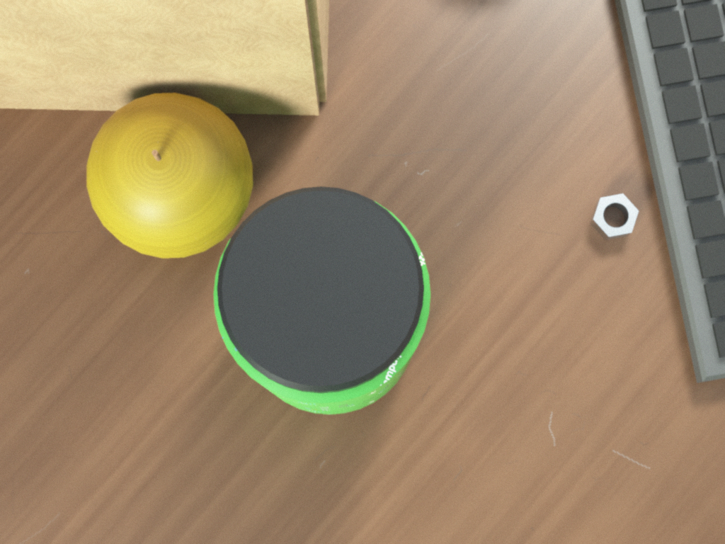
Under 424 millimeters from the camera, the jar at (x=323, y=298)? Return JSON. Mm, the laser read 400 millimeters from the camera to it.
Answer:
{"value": true}
